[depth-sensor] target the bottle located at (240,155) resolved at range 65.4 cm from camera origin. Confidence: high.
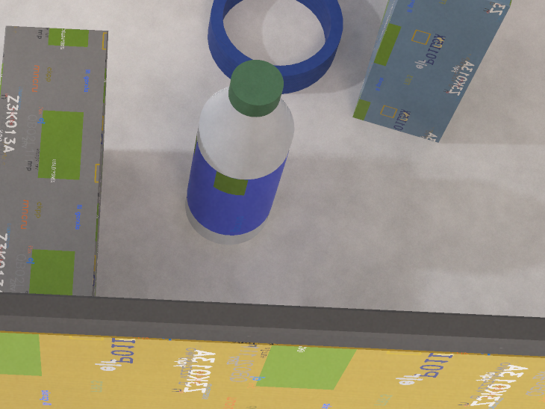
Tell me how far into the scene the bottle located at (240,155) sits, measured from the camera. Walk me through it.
Distance = 65.4 cm, as given
There's nothing to calculate: the depth is 65.4 cm.
